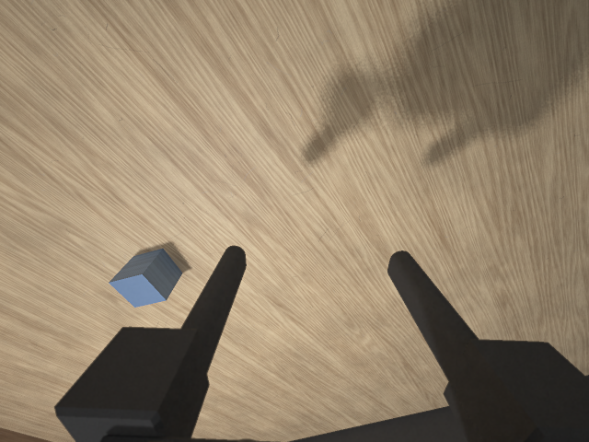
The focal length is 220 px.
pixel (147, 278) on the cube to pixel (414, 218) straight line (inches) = 9
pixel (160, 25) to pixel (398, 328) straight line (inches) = 14
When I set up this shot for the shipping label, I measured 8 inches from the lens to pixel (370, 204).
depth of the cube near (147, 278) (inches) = 8
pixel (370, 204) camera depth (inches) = 8
